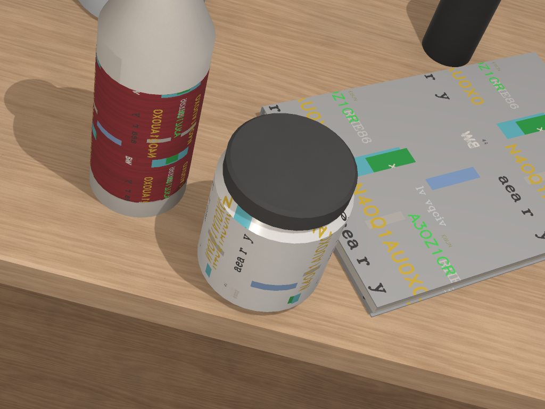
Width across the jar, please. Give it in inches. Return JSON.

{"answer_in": 2.9}

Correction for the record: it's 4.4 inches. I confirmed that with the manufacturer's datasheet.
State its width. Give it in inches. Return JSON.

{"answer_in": 4.4}

